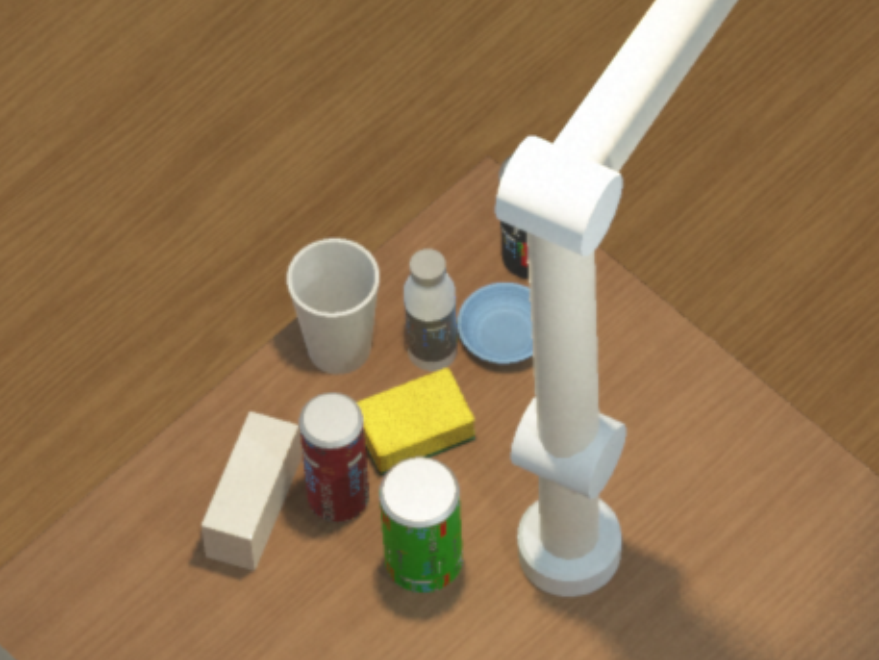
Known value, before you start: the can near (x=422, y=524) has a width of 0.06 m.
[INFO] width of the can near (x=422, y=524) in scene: 0.06 m
